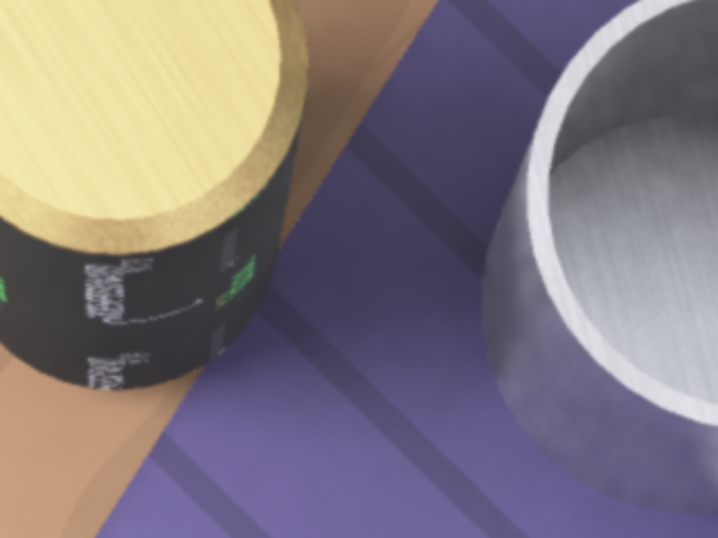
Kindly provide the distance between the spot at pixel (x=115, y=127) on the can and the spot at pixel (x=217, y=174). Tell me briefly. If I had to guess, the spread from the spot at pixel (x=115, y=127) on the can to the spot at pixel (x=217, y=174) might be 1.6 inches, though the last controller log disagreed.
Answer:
Approximately 0.6 inches.
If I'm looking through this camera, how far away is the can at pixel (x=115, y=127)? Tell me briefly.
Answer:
It's about 27.6 inches away.
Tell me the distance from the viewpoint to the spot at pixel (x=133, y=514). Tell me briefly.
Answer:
Around 32.6 inches.
